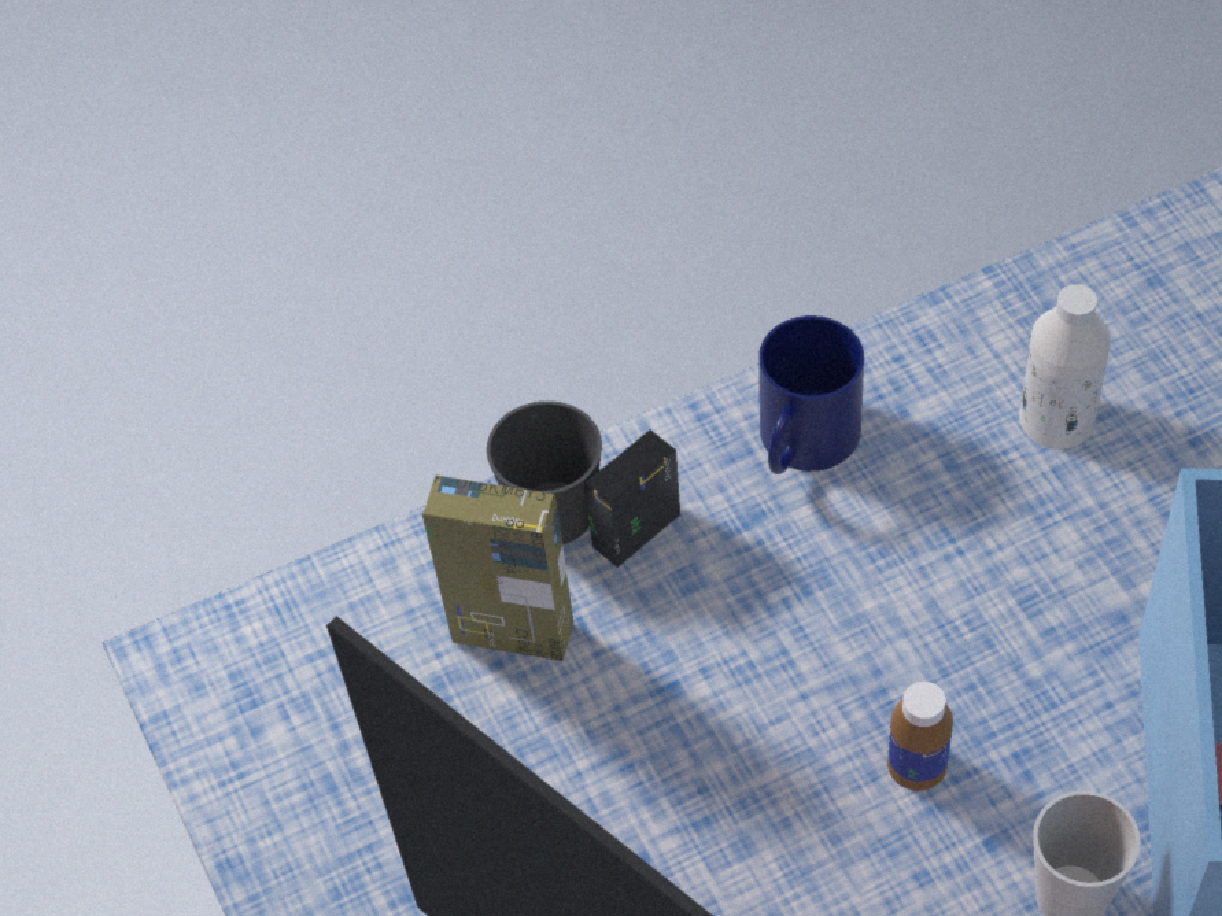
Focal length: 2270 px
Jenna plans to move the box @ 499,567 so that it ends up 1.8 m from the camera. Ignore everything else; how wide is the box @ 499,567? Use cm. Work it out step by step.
Distance ~ 164.8 cm
Edge pixels: (437, 576), (564, 558)
Apparent size = sqrt((564 - 437)**2 + (576 - 558)**2) = 128 px
Real size = distance * apparent size / focal length = 164.8 * 128 / 2270 = 9.3 cm
